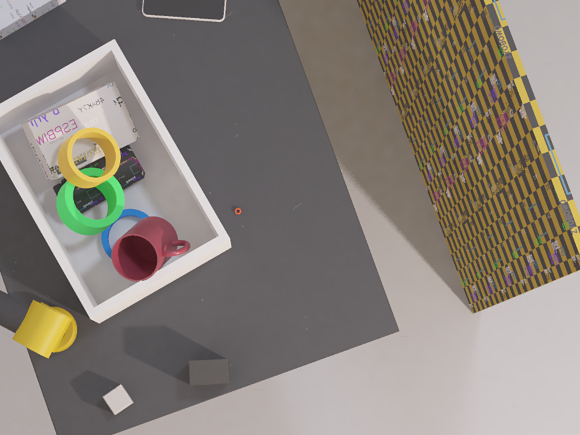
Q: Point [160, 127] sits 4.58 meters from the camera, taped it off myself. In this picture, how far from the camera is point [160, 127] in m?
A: 4.58
